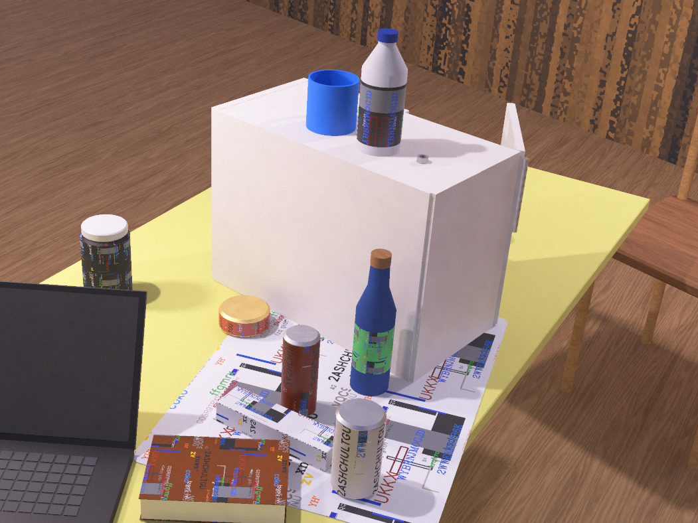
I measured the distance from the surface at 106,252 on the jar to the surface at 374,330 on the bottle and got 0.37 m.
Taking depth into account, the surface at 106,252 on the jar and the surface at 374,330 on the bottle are 0.37 m apart.
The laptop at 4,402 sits 1.05 m from the camera.
